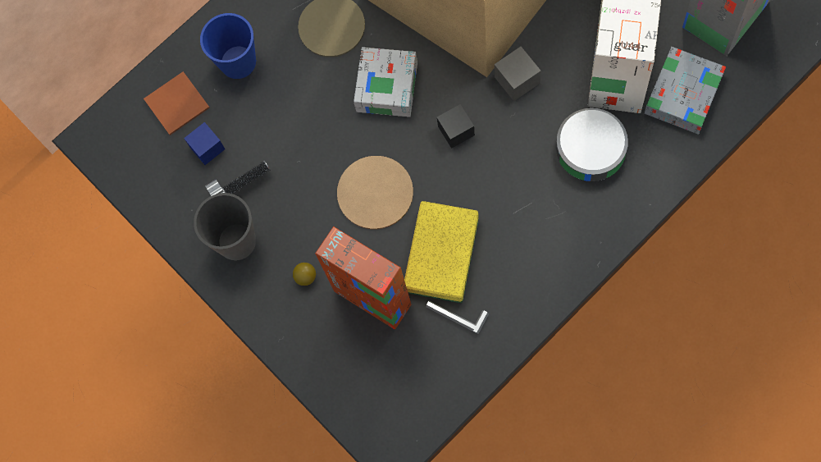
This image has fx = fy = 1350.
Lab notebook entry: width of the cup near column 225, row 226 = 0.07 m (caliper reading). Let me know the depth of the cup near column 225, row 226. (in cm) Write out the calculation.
Real size: about 7.0 cm (given)
Opposite edges: (199, 205), (255, 242)
Apparent size = sqrt((255 - 199)^2 + (242 - 205)^2) = 67 px
Distance = focal length * real size / apparent size = 1350 * 7.0 / 67 = 141.0 cm
